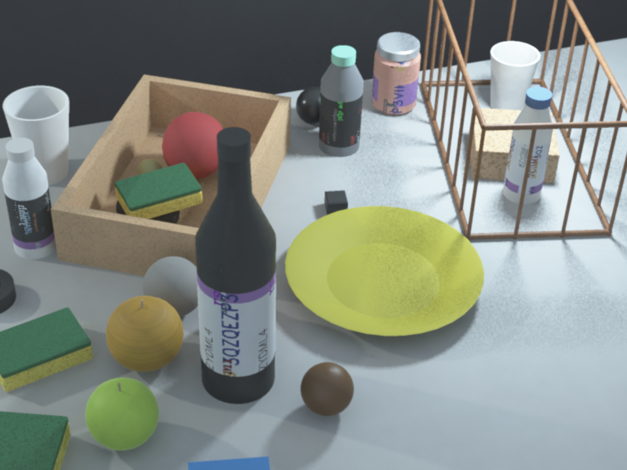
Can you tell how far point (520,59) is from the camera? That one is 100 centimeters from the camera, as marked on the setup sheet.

100 centimeters.

